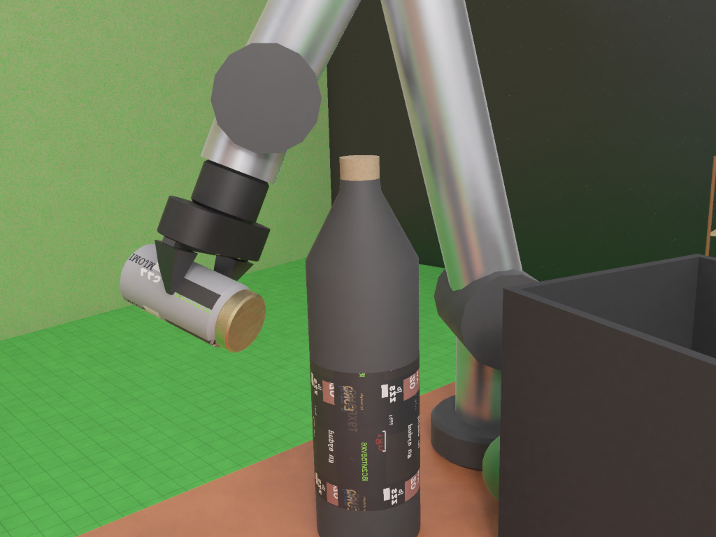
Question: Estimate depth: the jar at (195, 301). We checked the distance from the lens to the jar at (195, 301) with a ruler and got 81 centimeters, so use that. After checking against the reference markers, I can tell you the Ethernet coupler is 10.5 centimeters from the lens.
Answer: 81 centimeters

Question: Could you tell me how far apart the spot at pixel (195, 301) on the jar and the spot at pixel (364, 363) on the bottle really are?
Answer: 22.1 centimeters

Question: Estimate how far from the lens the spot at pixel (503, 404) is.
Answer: 69 centimeters

